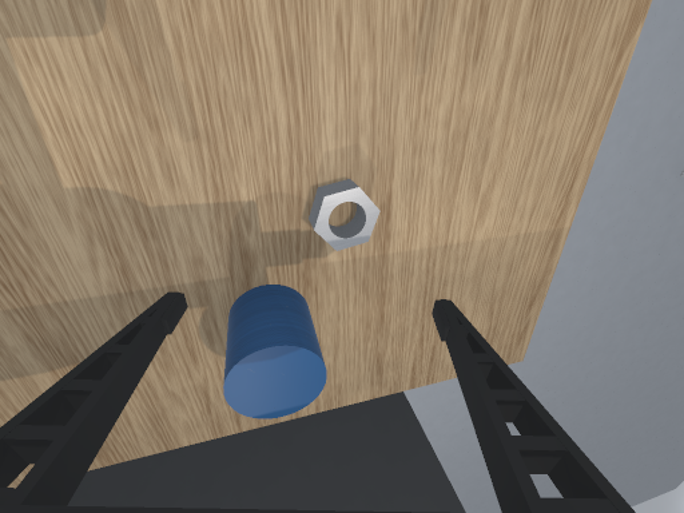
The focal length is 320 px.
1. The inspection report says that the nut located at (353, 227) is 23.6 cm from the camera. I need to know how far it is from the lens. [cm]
23.6 cm
